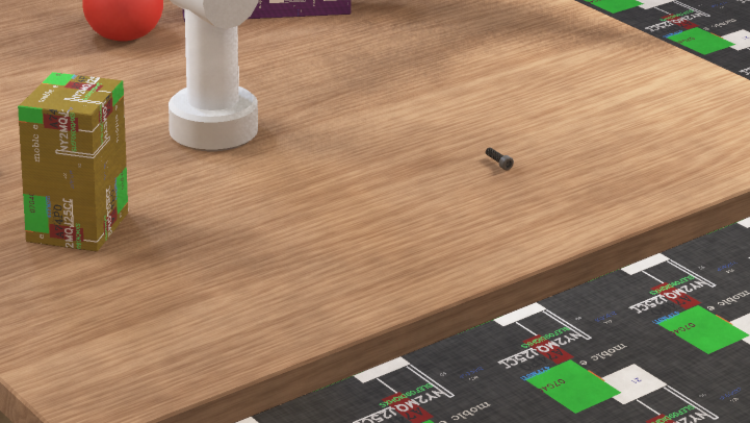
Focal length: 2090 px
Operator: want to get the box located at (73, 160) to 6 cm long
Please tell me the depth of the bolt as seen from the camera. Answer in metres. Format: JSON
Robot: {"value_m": 1.87}
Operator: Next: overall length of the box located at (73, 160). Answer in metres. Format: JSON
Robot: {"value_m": 0.14}
